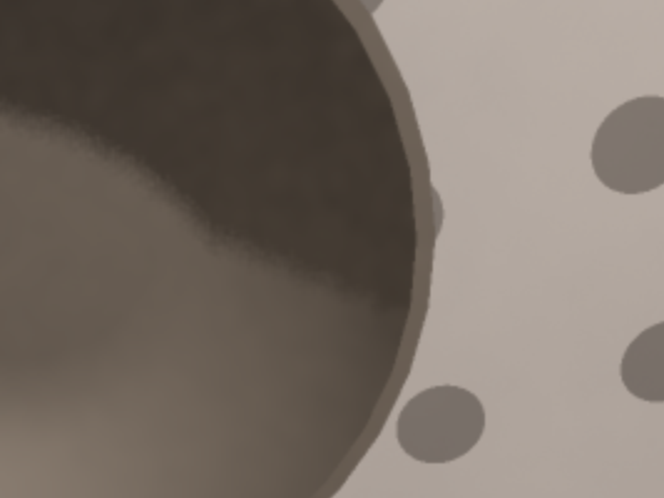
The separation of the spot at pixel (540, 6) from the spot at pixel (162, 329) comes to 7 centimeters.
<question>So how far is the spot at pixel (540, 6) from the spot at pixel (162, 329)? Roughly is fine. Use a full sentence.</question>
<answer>The distance from the spot at pixel (540, 6) to the spot at pixel (162, 329) is 7 centimeters.</answer>
